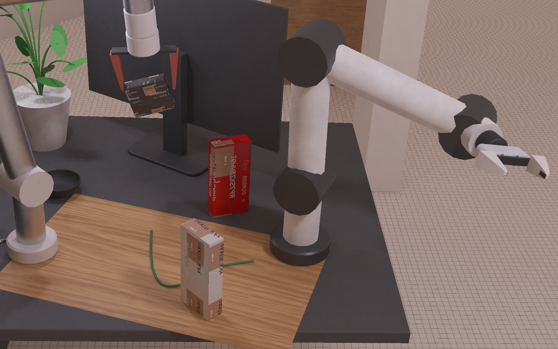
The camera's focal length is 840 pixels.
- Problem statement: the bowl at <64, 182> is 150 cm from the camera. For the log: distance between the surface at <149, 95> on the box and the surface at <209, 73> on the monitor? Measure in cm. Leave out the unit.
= 17
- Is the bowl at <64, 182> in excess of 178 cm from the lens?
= No
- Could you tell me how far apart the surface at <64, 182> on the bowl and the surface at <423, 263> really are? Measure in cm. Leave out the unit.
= 109
